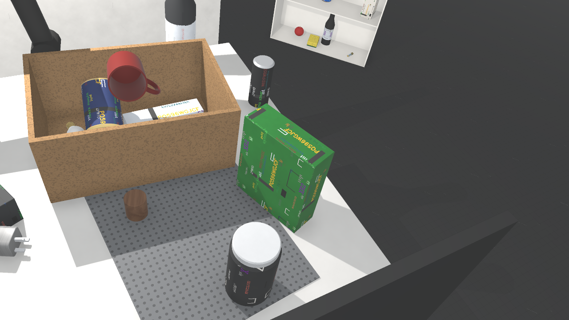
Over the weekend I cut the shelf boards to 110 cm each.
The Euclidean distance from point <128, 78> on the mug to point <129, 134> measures 19.4 cm.
